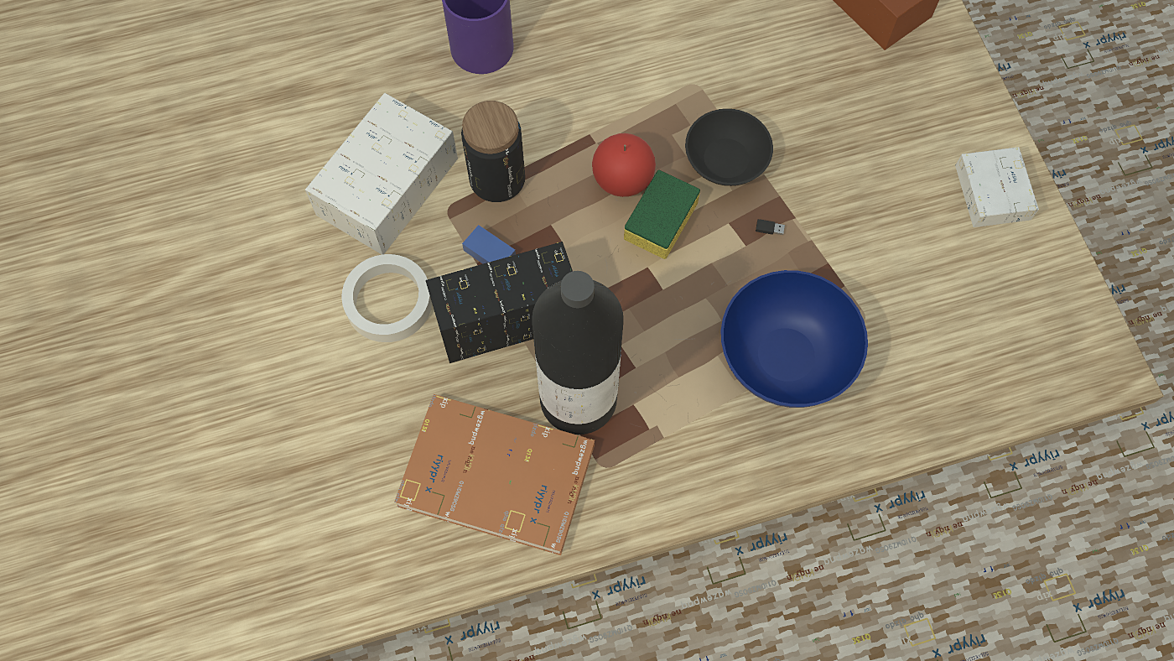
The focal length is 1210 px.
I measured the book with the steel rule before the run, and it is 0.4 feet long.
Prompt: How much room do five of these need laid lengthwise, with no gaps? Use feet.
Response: 2 feet.

